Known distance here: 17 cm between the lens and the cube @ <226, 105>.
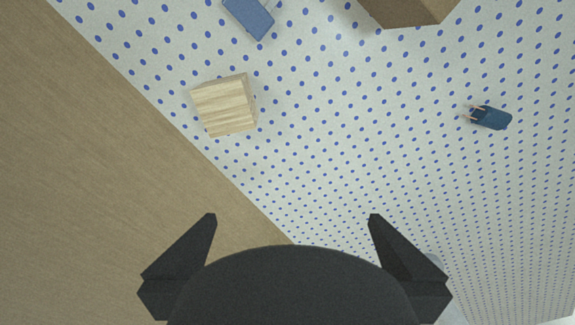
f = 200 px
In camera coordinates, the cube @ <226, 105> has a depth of 17 cm.
